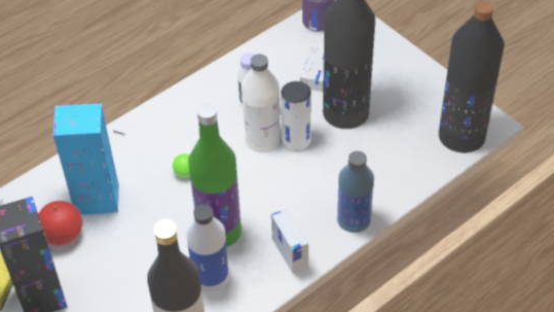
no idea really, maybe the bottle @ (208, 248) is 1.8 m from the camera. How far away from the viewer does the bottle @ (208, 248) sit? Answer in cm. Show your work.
Real span ~ 5.9 cm
Edges: (188, 250), (225, 245)
Span in pixels = sqrt((225 - 188)**2 + (250 - 245)**2) = 37 px
Focal length ~ 1070 px
Distance = focal length * real span / span in pixels = 1070 * 5.9 / 37 = 170.6 cm
